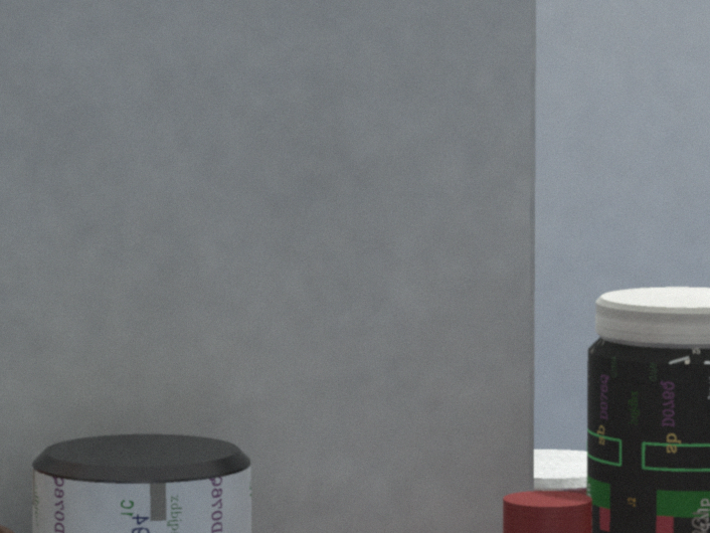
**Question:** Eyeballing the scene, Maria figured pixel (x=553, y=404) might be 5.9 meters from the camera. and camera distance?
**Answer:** 4.696 meters

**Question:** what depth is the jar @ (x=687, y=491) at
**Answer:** 1.194 meters

